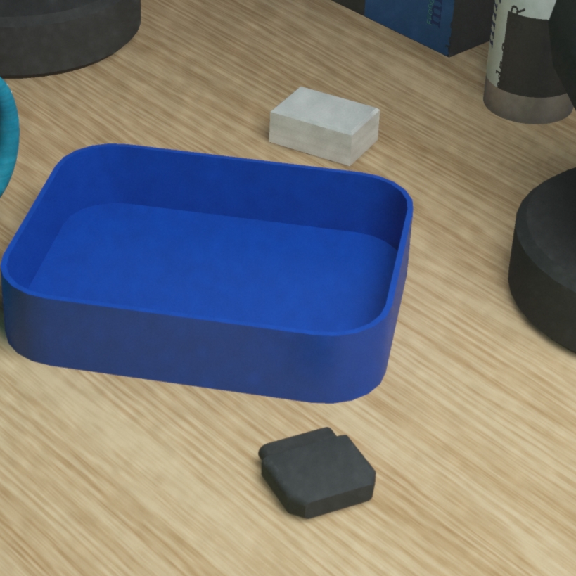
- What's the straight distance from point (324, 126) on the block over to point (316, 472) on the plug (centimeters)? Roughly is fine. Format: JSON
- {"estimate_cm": 24}
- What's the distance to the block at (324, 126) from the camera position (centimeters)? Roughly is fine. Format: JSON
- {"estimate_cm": 78}
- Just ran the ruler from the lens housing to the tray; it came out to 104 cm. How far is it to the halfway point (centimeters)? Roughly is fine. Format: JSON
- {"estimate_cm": 52}
